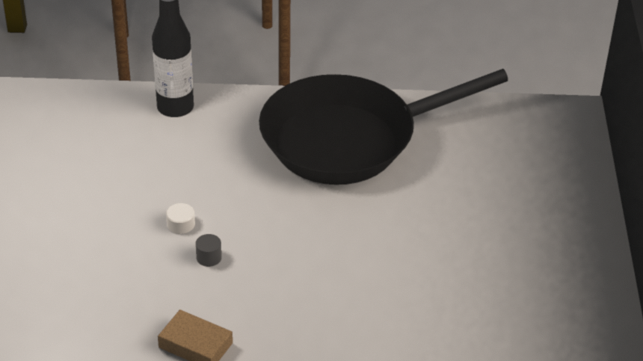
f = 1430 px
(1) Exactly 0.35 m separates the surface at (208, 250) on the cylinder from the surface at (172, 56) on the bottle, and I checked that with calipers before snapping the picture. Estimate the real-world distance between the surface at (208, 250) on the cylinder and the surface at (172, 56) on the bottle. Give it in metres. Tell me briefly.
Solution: 0.35 m, going by the figure you gave.
